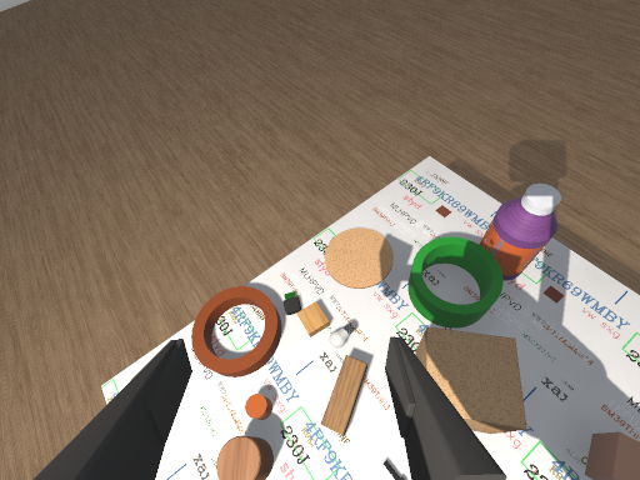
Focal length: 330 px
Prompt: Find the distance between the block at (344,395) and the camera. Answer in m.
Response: 0.34 m.

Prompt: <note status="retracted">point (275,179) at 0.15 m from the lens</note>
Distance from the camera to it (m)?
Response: 1.42 m.

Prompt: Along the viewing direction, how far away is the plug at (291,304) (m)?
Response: 0.42 m.

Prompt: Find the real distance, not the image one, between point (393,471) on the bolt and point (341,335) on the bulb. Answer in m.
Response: 0.14 m.

